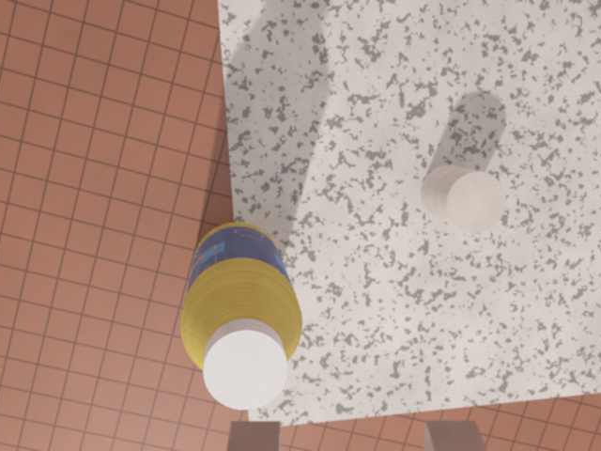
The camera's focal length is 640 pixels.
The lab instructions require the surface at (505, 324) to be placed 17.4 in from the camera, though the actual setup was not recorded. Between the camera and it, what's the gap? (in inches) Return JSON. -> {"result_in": 16.3}
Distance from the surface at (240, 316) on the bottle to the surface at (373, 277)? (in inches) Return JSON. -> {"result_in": 6.6}
